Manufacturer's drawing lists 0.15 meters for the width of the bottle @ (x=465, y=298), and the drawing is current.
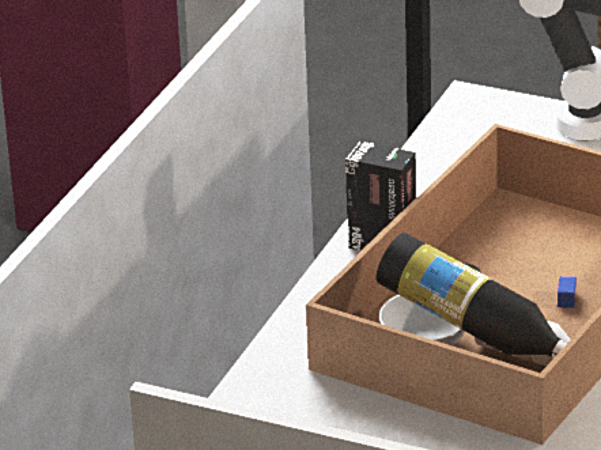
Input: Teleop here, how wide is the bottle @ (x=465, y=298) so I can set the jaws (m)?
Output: According to the information above, 0.15 meters.
